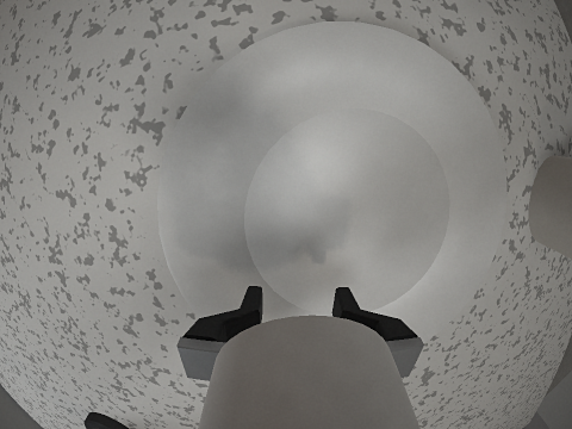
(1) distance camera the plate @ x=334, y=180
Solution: 15.7cm
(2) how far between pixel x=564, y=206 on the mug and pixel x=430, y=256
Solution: 13.1cm
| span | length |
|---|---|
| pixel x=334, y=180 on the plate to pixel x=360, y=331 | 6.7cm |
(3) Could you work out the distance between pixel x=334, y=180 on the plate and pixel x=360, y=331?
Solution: 6.7cm
